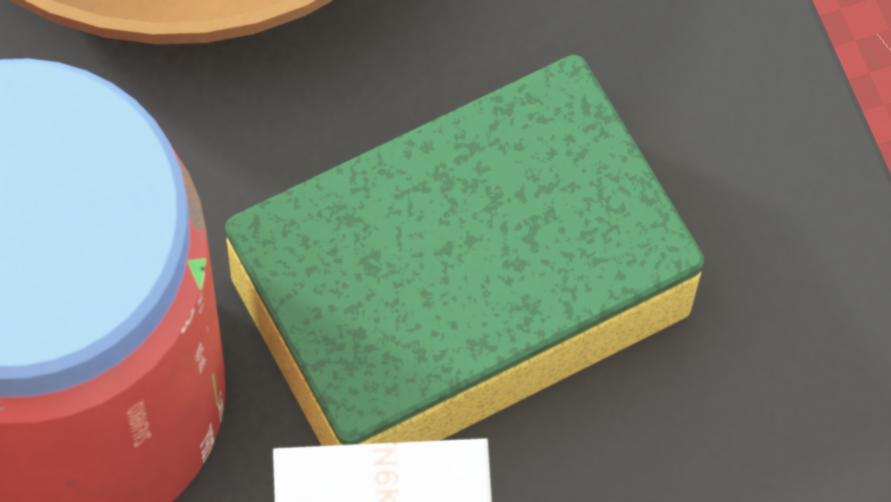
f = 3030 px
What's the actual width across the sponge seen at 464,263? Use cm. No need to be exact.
Around 7 cm

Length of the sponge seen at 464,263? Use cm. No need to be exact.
Around 10 cm

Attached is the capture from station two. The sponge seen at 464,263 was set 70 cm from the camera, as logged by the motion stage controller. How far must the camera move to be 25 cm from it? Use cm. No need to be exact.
45 cm

